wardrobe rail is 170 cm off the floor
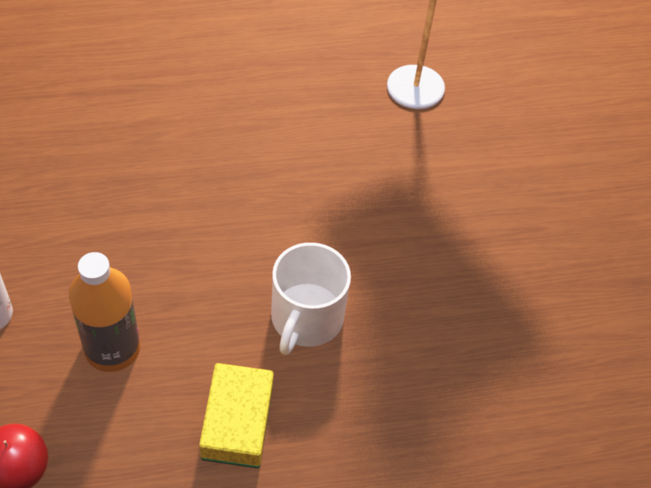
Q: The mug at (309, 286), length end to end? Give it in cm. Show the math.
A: Distance ≈ 111.3 cm
Edges: (310, 243), (310, 346)
Size in pixels = 346 − 243 = 103 px
Focal length ≈ 1000 px
Physical size = distance × size in pixels / focal length = 111.3 × 103 / 1000 = 11.5 cm
